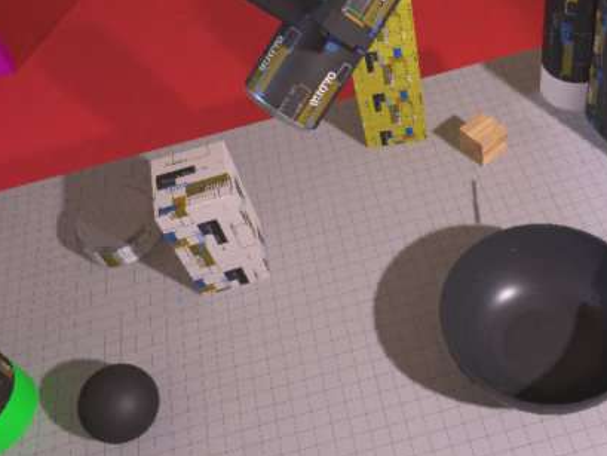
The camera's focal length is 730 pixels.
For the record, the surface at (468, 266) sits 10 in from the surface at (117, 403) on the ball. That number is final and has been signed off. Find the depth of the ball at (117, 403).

19.5 in

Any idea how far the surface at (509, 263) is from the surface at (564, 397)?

4 in

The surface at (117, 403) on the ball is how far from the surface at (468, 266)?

10 in

